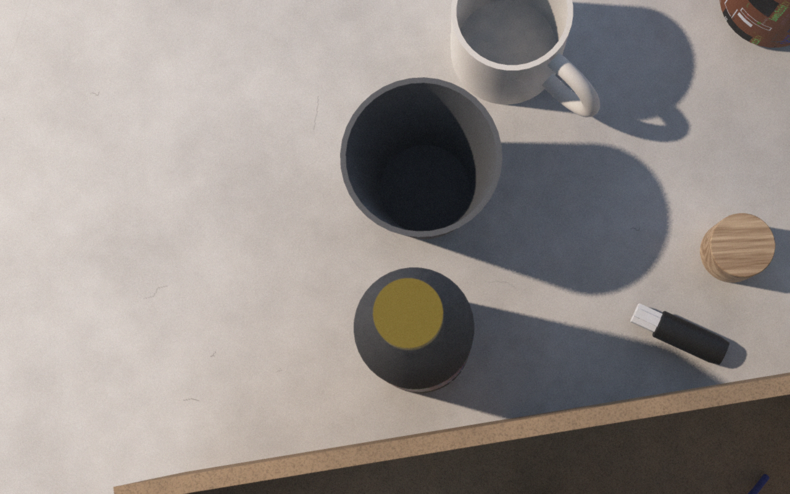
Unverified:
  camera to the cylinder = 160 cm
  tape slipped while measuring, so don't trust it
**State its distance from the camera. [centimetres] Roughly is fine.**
77 cm.

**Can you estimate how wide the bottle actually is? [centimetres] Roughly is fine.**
6 cm.

